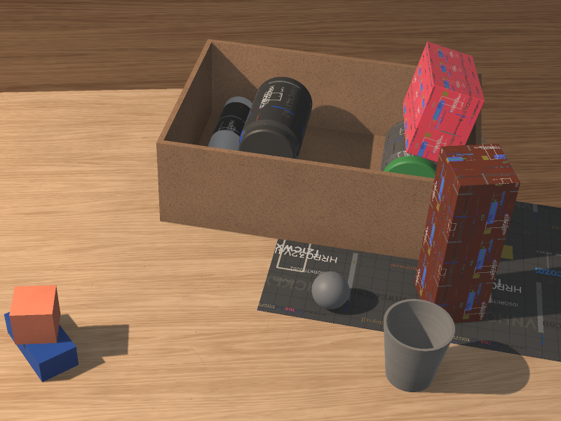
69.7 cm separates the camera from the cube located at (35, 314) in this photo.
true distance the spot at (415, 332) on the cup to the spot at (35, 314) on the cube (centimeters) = 30.1
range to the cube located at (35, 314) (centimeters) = 69.7
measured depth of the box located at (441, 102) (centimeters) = 80.3
